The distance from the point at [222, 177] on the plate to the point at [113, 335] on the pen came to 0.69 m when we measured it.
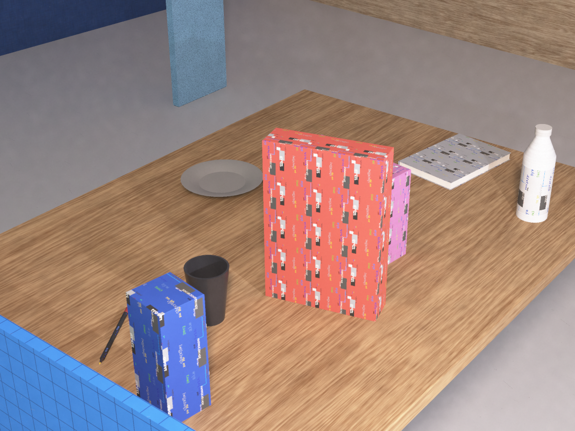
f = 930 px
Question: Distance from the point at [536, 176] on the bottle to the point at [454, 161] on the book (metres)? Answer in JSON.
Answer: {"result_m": 0.33}

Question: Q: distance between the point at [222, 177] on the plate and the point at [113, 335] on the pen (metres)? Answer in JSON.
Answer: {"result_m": 0.69}

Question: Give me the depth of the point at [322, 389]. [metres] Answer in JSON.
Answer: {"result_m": 1.64}

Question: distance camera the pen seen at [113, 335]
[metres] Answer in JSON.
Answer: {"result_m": 1.77}

